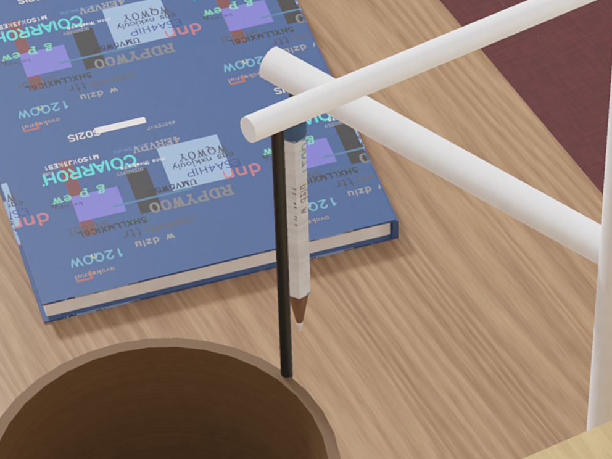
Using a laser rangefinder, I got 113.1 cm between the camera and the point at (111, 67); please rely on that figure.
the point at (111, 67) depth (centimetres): 113.1
